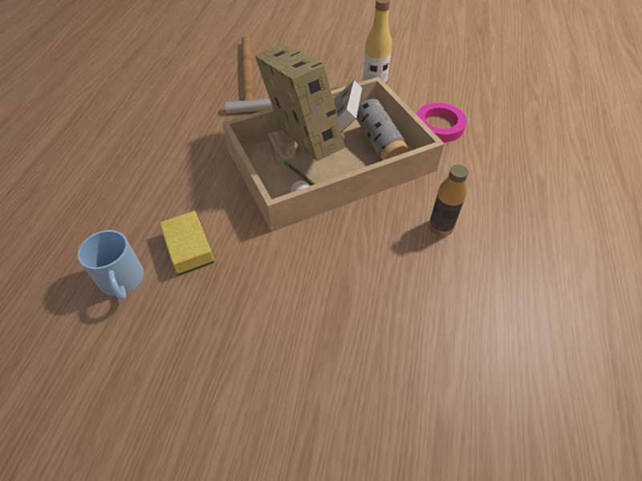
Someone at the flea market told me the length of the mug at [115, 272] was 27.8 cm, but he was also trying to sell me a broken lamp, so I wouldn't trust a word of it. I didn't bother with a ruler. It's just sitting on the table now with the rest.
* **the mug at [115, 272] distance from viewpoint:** 73.9 cm
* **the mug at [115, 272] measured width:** 7.8 cm
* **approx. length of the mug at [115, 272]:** 11.4 cm
